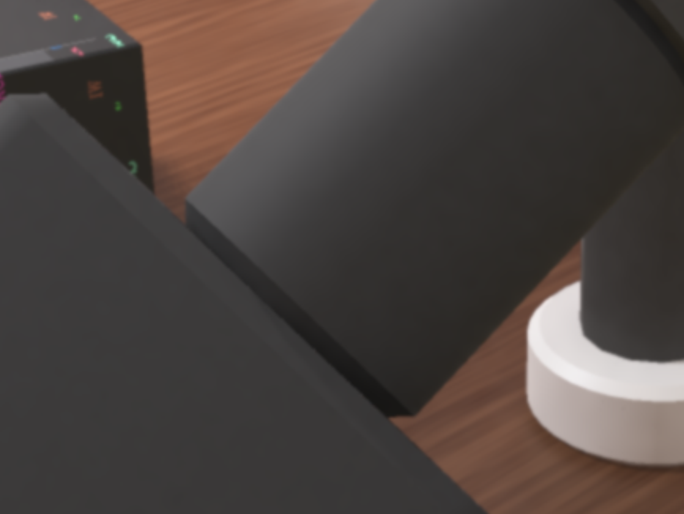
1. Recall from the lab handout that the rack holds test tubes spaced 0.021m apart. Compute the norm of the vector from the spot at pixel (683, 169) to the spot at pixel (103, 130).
That's roughly 0.229m.
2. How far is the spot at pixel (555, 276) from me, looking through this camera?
That's 0.831m.
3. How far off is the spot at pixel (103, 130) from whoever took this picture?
It's roughly 0.527m from the lens.
